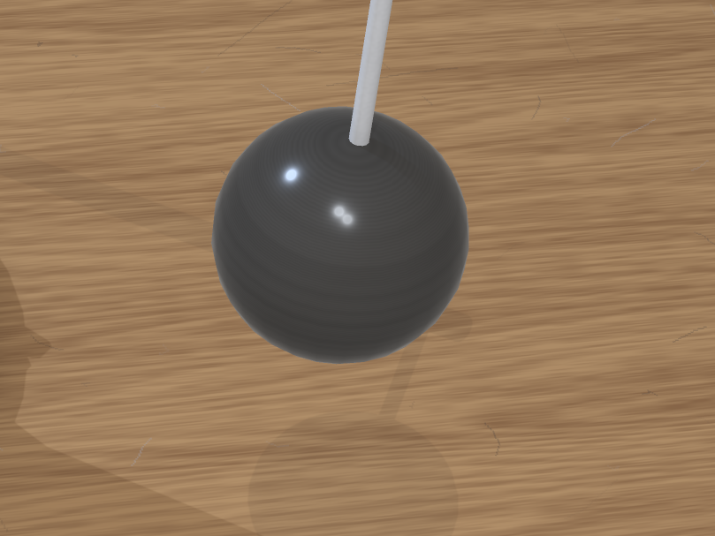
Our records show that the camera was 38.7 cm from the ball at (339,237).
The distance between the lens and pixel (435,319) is 40.5 cm.
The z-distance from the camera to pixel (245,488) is 56.8 cm.
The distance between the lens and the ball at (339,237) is 38.7 cm.
